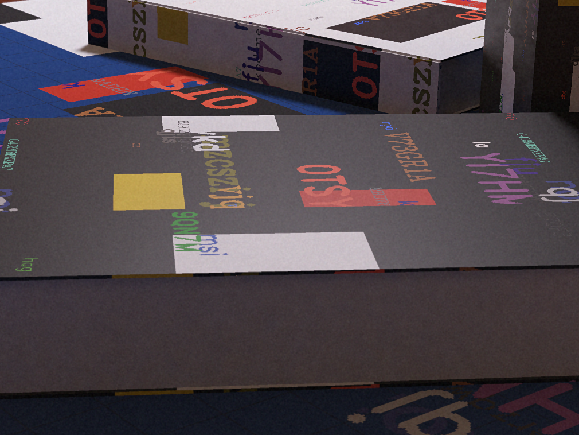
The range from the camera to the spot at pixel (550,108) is 53 centimeters.
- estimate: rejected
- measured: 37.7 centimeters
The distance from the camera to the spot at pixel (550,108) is 37.7 centimeters.
